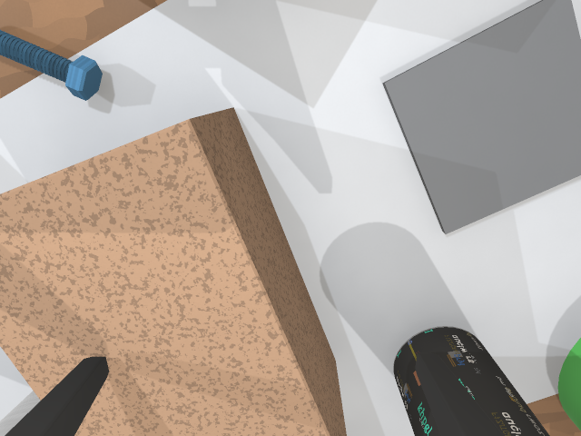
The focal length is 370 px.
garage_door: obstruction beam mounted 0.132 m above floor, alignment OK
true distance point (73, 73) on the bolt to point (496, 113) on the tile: 0.185 m
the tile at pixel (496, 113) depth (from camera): 0.168 m
